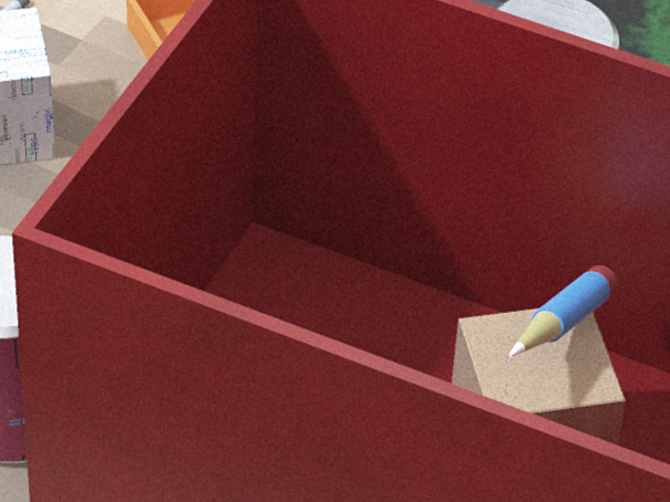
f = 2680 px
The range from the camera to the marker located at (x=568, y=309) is 141 cm.
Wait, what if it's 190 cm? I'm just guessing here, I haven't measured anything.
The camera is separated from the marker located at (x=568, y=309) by 141 cm.
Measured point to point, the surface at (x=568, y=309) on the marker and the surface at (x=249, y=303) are 22 cm apart.
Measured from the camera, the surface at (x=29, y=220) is 129 cm away.
